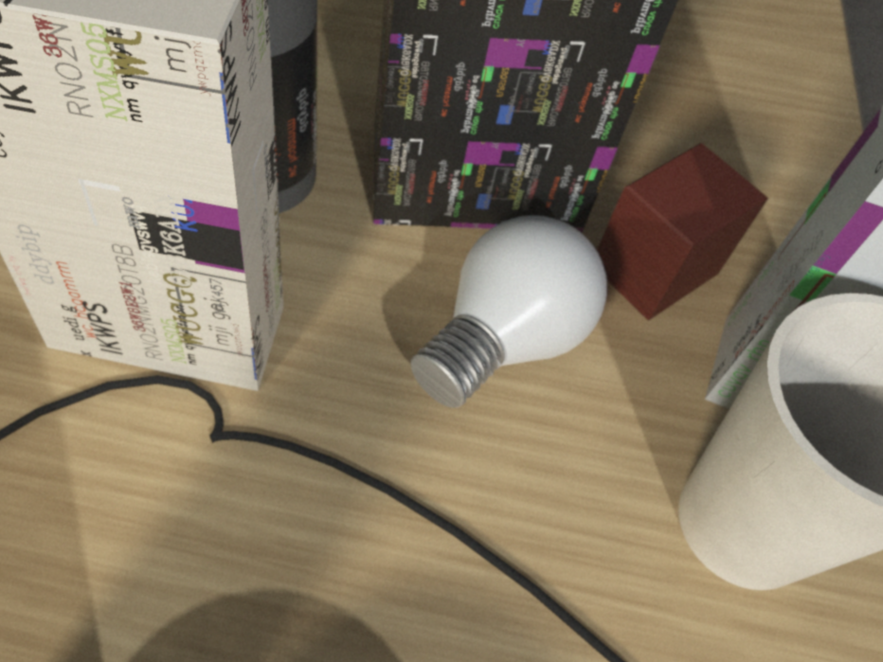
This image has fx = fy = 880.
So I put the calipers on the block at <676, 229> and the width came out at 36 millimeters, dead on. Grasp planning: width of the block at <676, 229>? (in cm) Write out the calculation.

Actual size = 3.6 cm (as stated)
There's nothing to calculate: the width is 3.6 cm.
